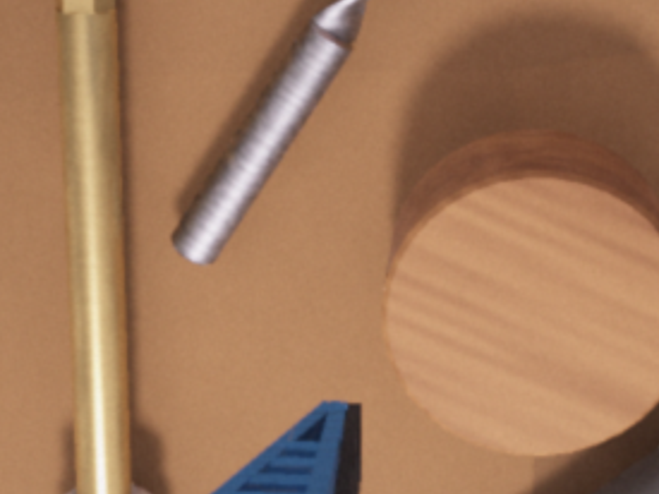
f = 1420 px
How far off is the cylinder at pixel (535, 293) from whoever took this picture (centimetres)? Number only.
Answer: 19
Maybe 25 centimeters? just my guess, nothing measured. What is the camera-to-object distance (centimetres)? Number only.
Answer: 19
